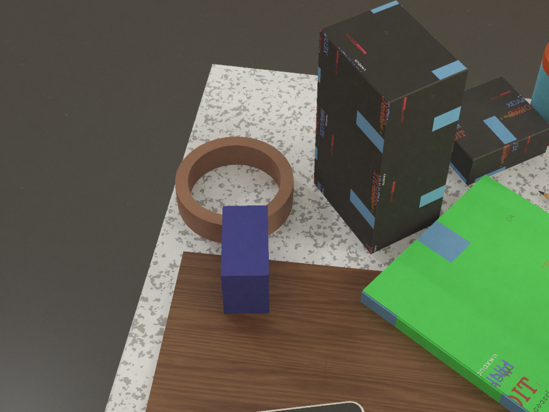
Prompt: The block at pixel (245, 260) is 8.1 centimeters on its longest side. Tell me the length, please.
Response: 8.1 centimeters.

